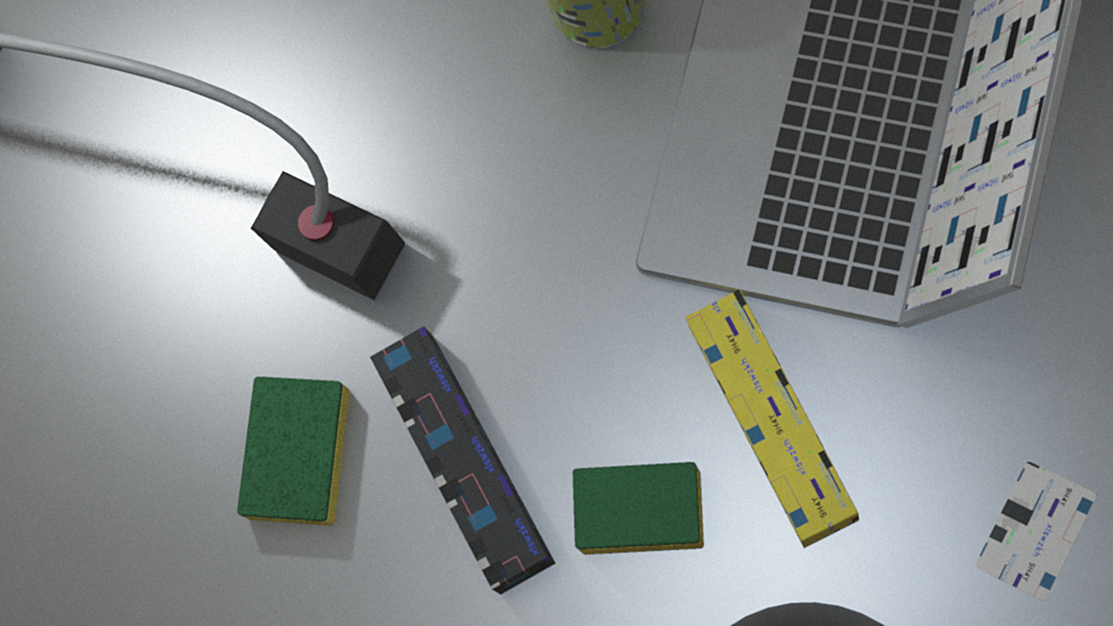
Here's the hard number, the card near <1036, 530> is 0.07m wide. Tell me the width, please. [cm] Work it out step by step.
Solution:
True size ≈ 7.0 cm (as stated)
Answer: 7.0 cm
